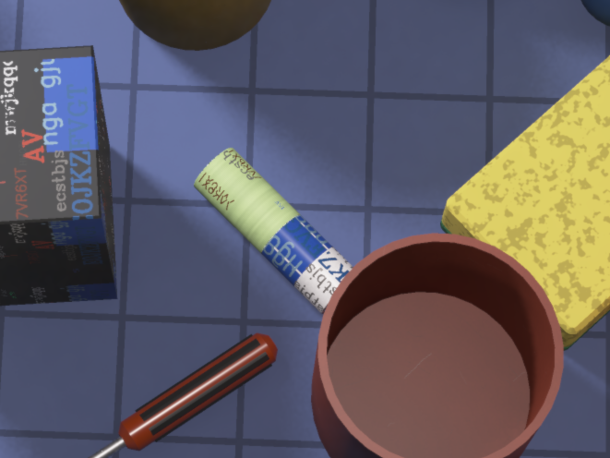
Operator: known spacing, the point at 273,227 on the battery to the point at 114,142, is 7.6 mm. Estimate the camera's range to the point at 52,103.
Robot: 83.2 cm
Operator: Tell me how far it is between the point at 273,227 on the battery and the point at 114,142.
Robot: About 7.6 cm, going by the photo. Is 7.6 mm a typo?
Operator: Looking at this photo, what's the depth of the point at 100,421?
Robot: 92.3 cm
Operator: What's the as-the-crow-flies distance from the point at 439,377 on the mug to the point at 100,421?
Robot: 12.9 cm
